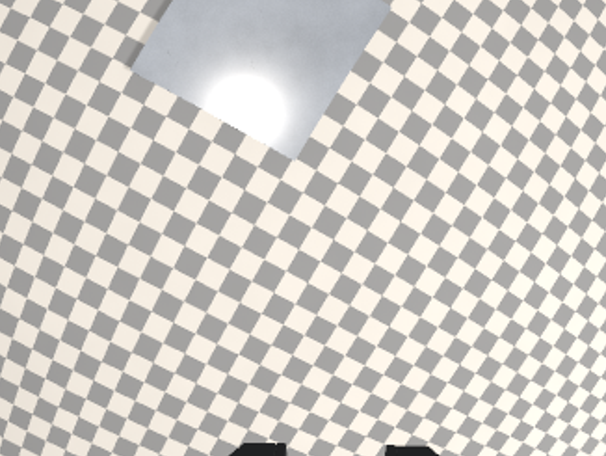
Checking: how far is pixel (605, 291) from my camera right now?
324 mm
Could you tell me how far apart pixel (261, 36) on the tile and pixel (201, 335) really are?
165 mm
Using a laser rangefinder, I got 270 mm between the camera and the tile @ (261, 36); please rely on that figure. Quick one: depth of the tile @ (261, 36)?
270 mm
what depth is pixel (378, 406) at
317 mm
